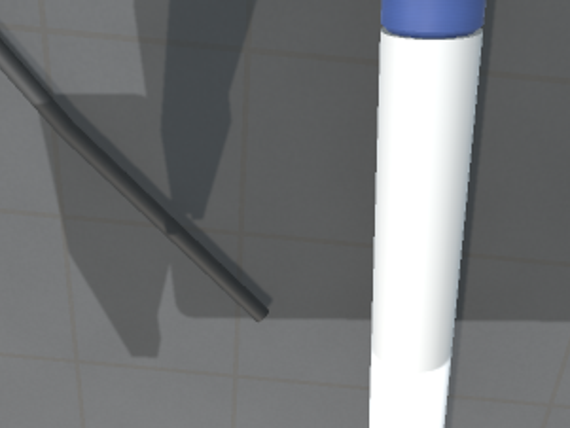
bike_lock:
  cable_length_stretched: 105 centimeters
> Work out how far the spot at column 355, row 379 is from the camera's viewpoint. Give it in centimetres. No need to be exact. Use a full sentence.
The camera is separated from the spot at column 355, row 379 by 14 centimeters.
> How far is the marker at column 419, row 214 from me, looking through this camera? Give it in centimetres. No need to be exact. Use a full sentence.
The depth at the marker at column 419, row 214 is 11 centimeters.
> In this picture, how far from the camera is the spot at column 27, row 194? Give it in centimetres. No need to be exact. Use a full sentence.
The depth at the spot at column 27, row 194 is 13 centimeters.
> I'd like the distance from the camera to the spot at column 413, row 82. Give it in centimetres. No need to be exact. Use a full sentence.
Relative to the camera, the spot at column 413, row 82 sits at a depth of 10 centimeters.
